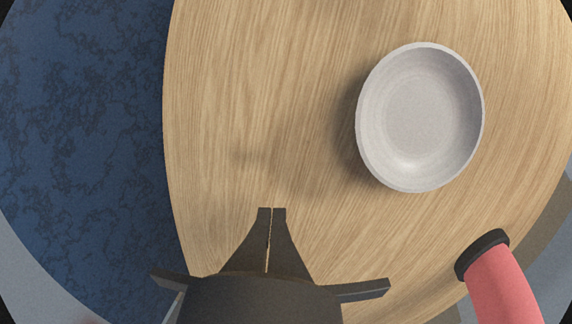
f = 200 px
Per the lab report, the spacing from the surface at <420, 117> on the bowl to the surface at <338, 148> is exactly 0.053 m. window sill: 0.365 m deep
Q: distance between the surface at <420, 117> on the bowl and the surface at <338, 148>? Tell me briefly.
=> It's 0.053 m.
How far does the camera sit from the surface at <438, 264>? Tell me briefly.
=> 0.145 m from the camera.
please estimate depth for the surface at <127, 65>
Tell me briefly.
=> It's 0.272 m away.
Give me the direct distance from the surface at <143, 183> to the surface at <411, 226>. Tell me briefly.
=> It comes to 0.567 m.
